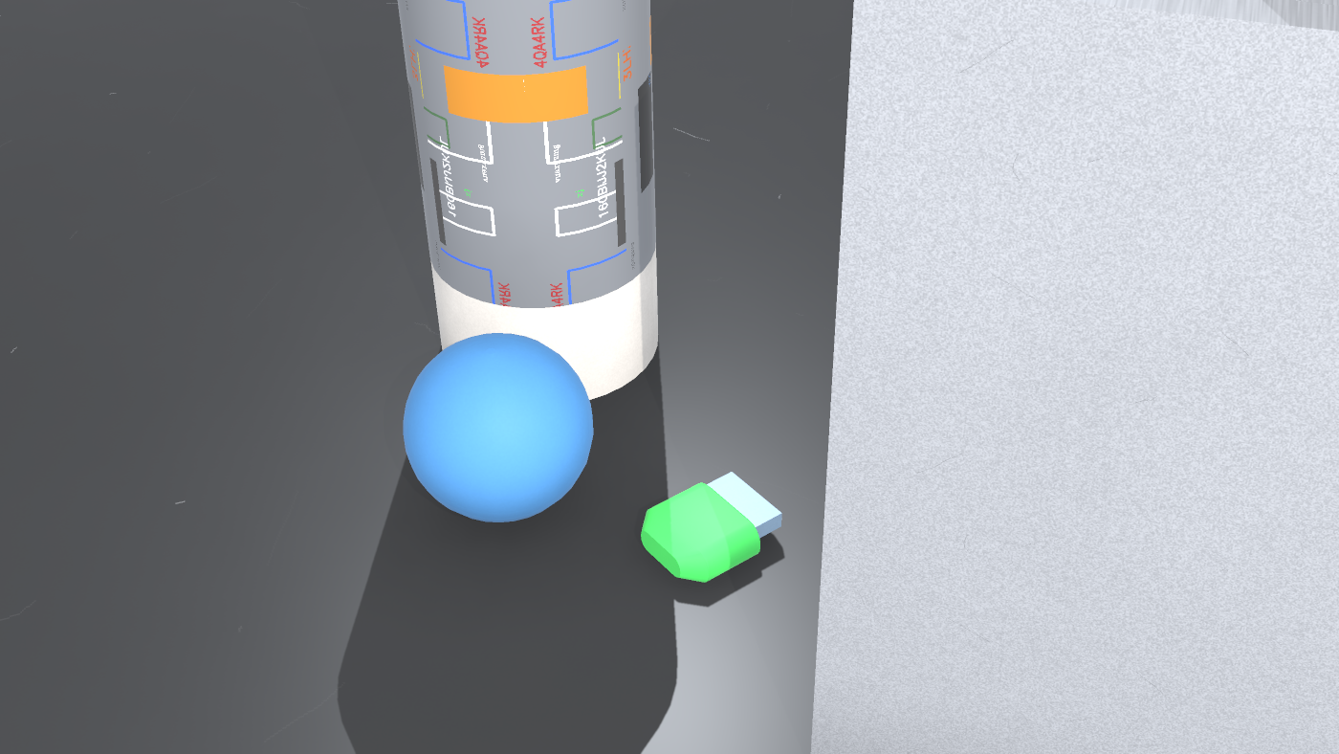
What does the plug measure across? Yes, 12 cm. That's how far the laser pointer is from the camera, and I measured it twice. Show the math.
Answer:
Depth: about 47.6 cm
Endpoints: (654, 557), (765, 500)
Span in pixels = sqrt((765 - 654)^2 + (557 - 500)^2) = 125 px
Focal length: about 1610 px
True span = depth * span in pixels / focal length = 47.6 * 125 / 1610 = 3.7 cm
